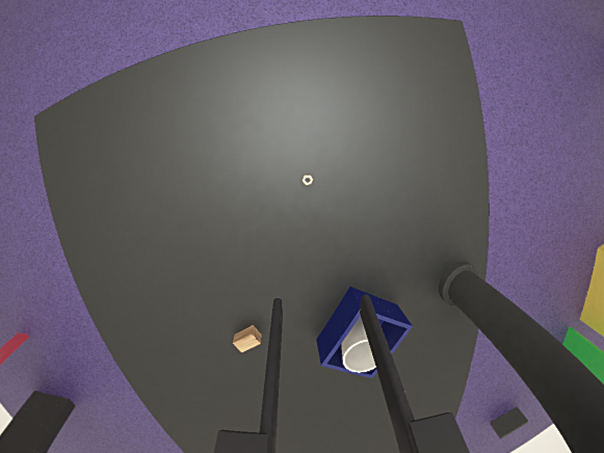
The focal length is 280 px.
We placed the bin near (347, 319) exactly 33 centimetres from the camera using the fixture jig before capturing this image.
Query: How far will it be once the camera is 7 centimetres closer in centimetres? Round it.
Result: 26 centimetres
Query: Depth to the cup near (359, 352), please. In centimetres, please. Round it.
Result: 35 centimetres
